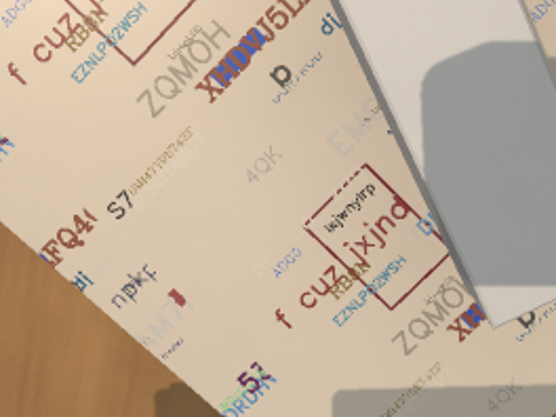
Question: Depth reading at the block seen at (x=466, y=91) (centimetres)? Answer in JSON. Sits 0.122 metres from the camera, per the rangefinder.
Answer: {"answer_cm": 12.2}

